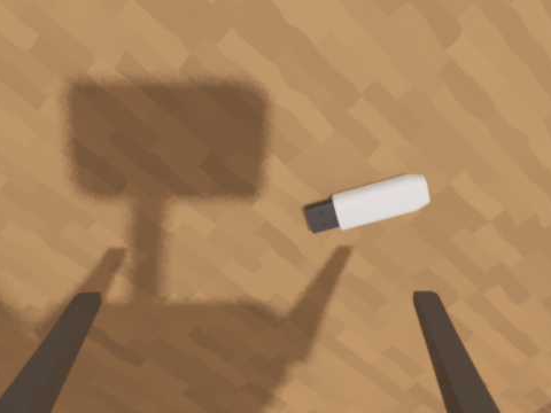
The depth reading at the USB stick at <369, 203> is 0.206 m.
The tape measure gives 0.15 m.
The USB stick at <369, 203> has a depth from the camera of 0.15 m.
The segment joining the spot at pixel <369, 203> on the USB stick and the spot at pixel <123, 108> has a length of 0.075 m.
